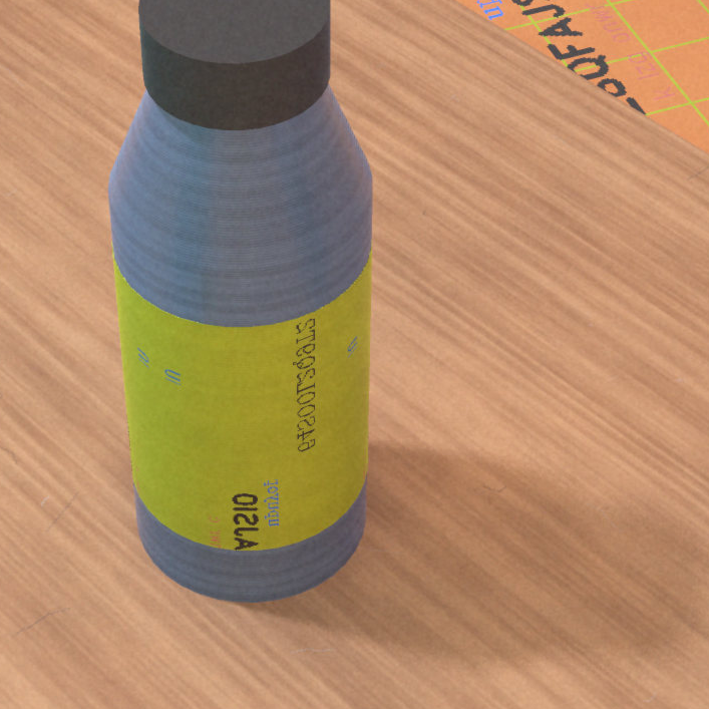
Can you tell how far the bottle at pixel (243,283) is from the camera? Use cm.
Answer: 35.9 centimeters
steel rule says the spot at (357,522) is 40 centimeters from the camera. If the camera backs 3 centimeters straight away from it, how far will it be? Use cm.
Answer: 43 centimeters
